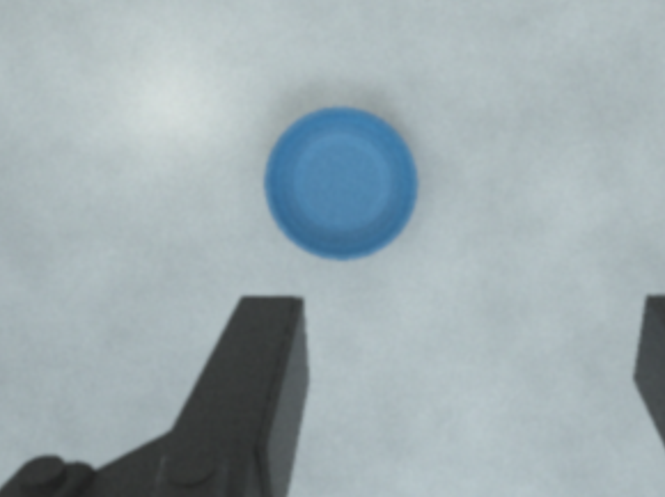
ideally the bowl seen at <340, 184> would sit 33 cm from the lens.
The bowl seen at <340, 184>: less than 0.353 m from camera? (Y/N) N.
